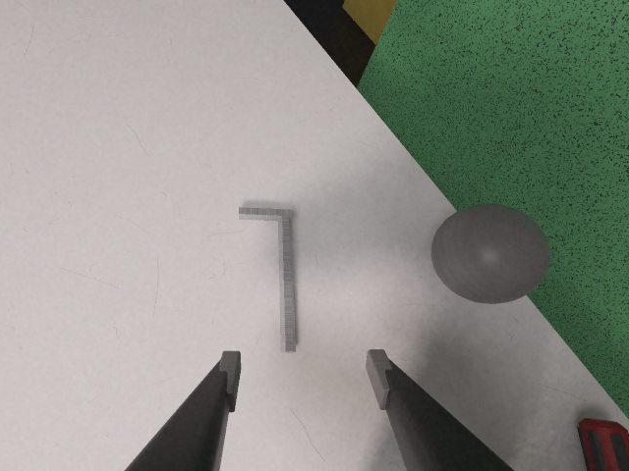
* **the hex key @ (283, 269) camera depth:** 176 millimetres
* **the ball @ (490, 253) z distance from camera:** 161 millimetres
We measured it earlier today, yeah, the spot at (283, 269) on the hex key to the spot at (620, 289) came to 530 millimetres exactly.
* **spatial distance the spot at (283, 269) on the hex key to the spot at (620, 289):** 530 millimetres
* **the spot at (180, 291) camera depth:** 164 millimetres
